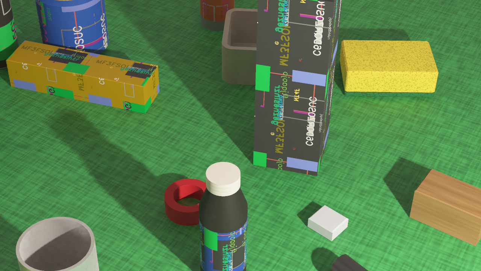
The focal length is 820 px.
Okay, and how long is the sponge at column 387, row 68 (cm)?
About 11.8 cm.

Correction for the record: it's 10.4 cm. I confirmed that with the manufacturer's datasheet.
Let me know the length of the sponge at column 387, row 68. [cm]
10.4 cm.

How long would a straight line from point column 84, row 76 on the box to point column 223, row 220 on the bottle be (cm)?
About 29.8 cm.

